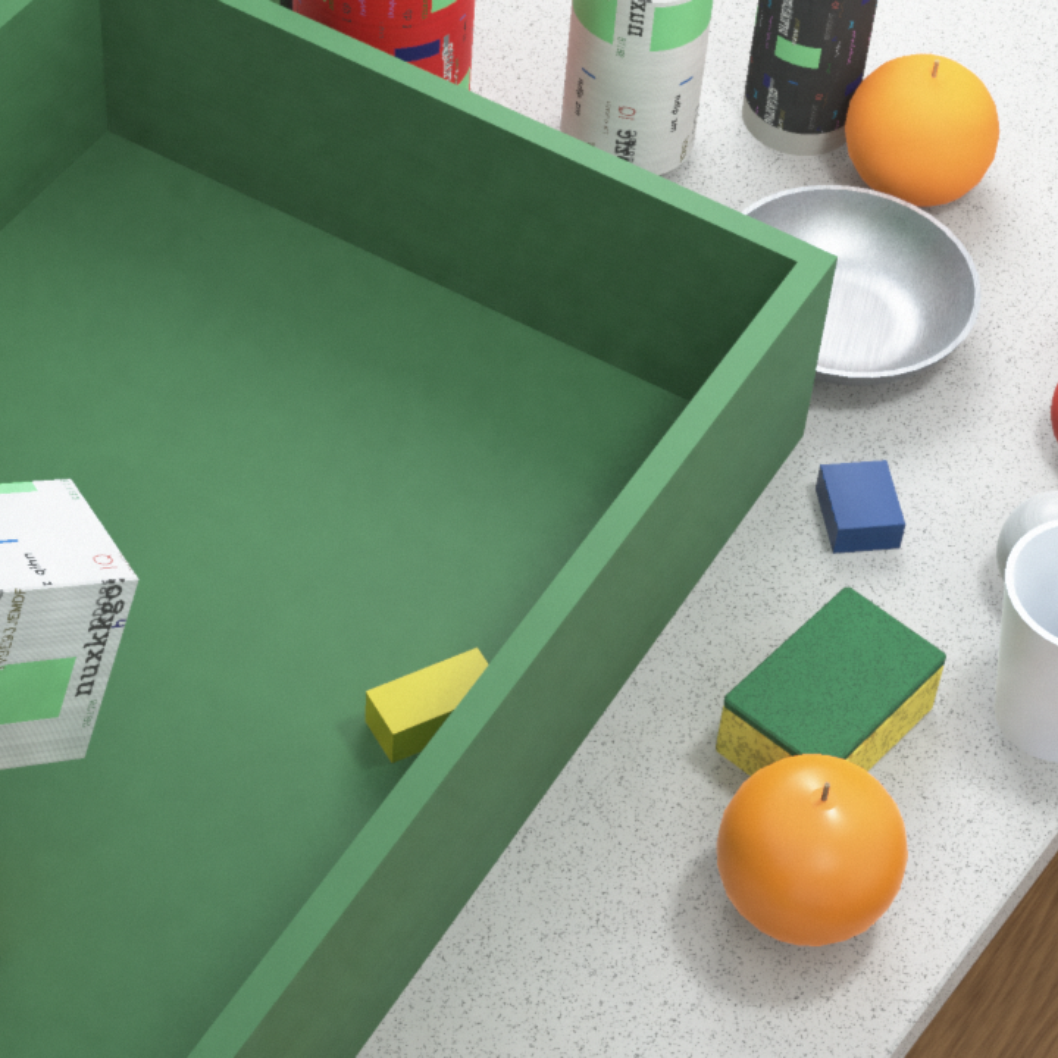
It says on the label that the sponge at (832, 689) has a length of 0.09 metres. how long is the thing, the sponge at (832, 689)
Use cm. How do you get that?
Physical size ≈ 9.0 cm (from the question)
So the length is 9.0 cm.
